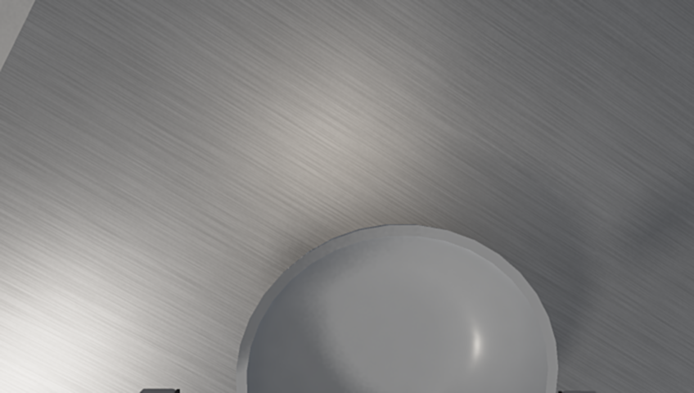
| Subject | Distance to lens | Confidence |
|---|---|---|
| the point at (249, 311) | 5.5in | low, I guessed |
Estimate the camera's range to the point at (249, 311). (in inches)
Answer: 6.3
